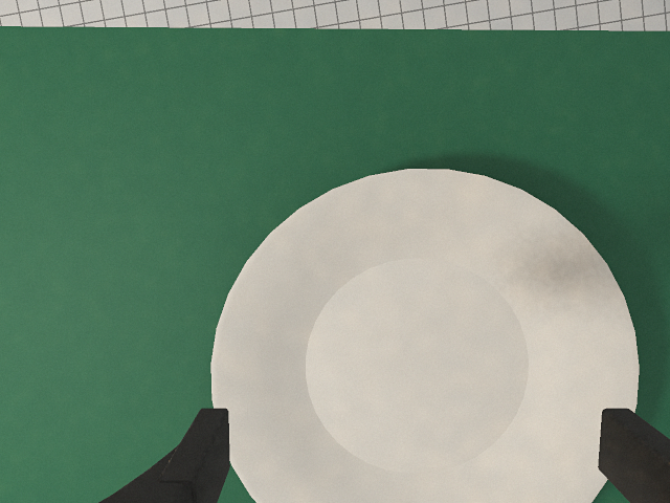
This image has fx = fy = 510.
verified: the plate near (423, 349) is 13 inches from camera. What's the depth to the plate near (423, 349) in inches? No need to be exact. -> 13
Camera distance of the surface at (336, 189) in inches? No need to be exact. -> 12
